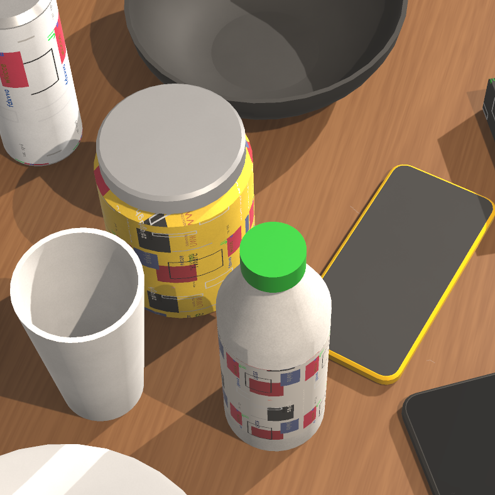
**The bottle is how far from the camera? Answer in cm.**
57

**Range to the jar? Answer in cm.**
62

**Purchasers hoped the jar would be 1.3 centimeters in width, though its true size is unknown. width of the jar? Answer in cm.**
8.2

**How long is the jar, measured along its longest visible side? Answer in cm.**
13.6

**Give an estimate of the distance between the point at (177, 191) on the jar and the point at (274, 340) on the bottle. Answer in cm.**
9.7

